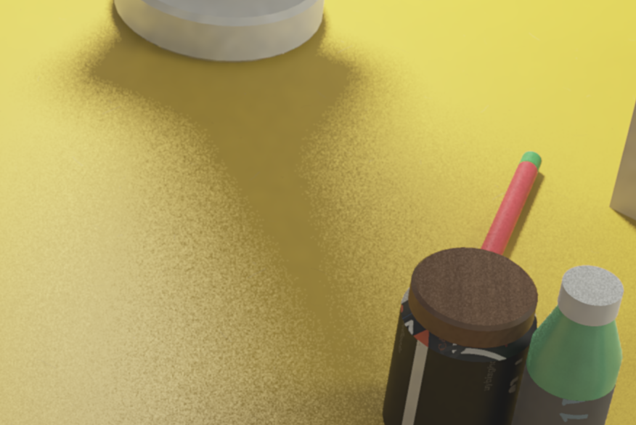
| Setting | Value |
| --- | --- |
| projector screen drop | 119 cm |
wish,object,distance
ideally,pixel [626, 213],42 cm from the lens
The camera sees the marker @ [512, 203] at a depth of 119.8 cm.
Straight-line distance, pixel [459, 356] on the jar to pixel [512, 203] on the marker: 23.7 cm.
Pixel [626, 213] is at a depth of 122.2 cm.
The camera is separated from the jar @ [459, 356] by 97.9 cm.
